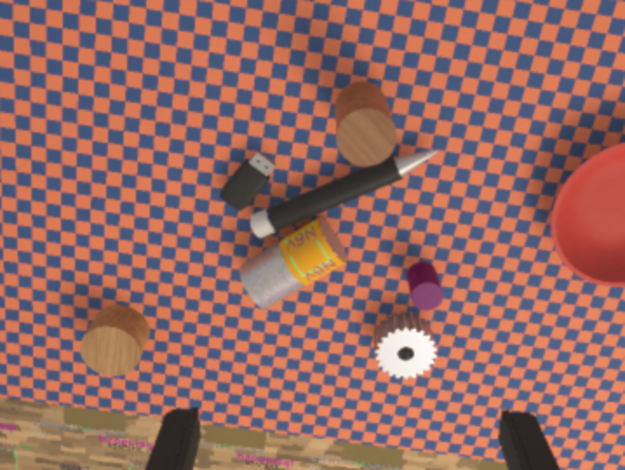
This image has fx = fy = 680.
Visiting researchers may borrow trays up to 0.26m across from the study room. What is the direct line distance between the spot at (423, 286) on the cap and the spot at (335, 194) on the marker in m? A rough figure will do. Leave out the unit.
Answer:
0.08
